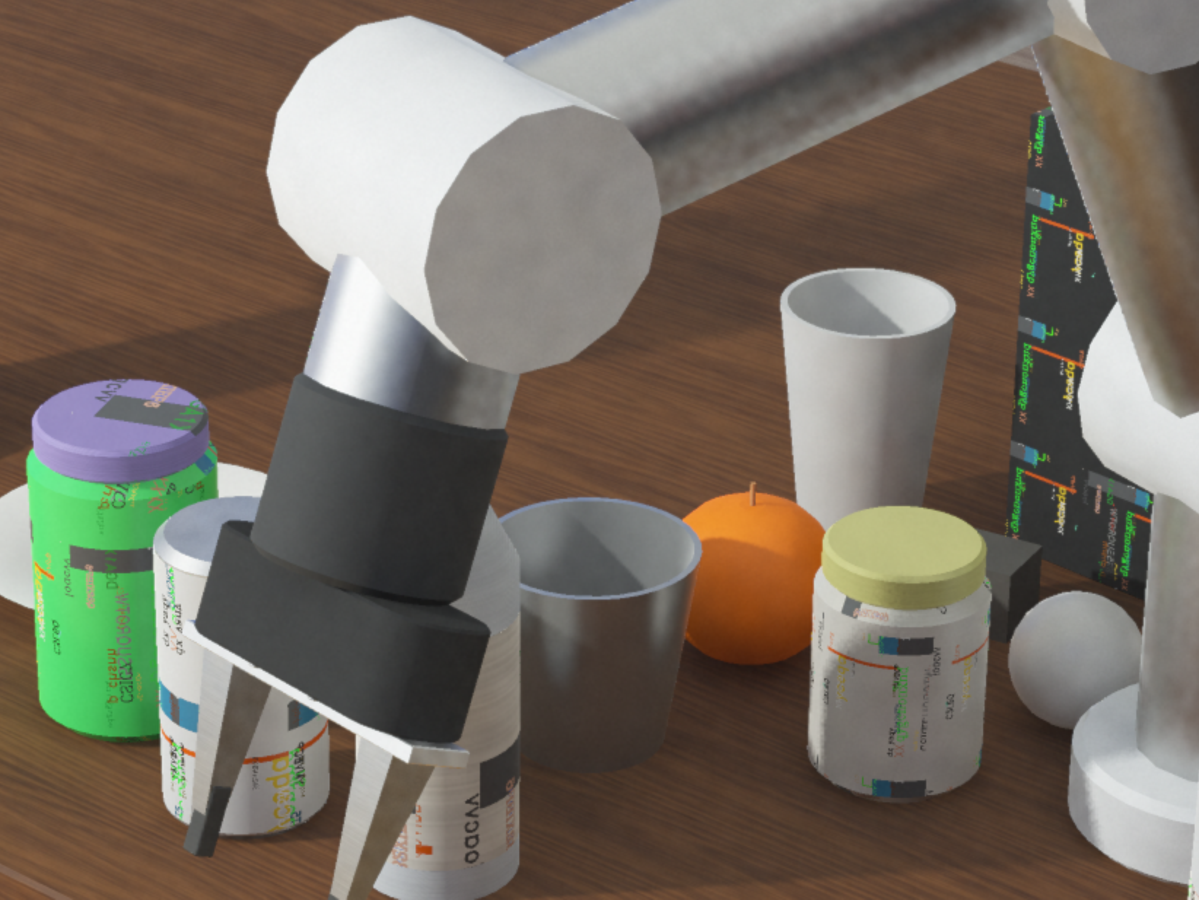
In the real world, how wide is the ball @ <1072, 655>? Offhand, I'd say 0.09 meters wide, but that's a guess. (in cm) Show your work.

Depth ≈ 163.0 cm
Edges: (1017, 694), (1127, 614)
Size in the image = √((1127 − 1017)² + (694 − 614)²) = 136 px
Focal length ≈ 3970 px
True size = depth × size in the image / focal length = 163.0 × 136 / 3970 = 5.6 cm
